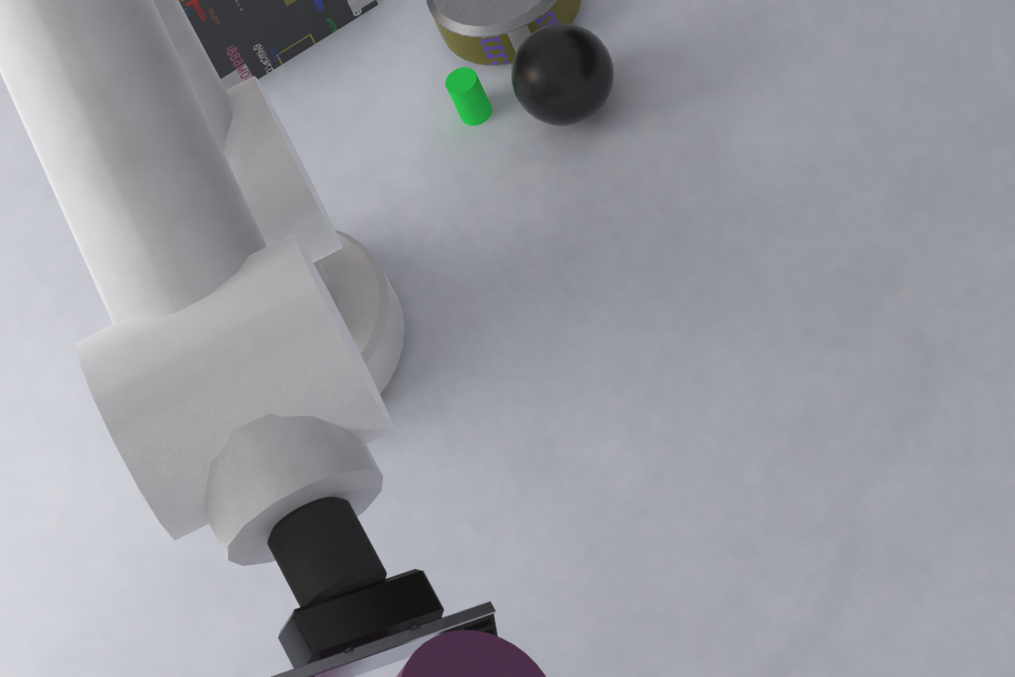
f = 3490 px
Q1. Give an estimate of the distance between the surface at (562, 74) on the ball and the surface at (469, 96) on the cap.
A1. 0.07 m

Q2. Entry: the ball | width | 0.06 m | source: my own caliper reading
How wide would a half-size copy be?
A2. 0.03 m

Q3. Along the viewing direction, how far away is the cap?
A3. 2.09 m

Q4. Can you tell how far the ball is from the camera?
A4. 2.05 m

